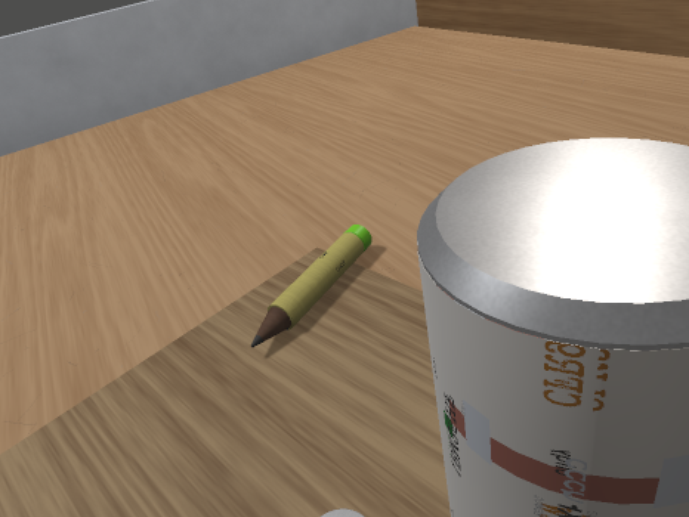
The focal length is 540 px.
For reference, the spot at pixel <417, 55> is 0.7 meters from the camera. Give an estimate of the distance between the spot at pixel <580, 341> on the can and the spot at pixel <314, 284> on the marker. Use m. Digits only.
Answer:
0.213
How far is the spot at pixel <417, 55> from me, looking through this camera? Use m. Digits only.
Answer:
0.7
